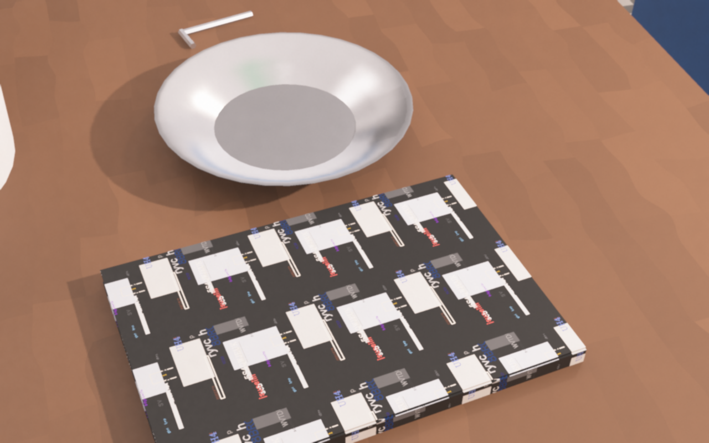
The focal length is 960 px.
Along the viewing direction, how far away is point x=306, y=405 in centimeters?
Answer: 43.6 cm
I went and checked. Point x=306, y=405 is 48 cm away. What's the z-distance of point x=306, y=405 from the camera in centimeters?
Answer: 48 cm
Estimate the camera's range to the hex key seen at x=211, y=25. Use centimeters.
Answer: 75.1 cm
